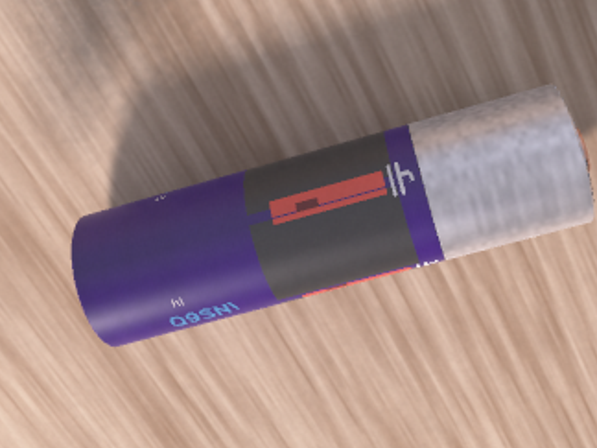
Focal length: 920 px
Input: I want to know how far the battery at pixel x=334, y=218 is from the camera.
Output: 11.2 centimetres
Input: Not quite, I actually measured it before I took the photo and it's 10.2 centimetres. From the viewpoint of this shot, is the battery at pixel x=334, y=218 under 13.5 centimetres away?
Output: yep
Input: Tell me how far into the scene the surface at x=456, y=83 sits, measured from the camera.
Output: 11 centimetres
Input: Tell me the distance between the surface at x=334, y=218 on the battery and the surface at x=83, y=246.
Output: 3 centimetres
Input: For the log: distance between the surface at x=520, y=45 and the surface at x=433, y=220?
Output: 2.5 centimetres
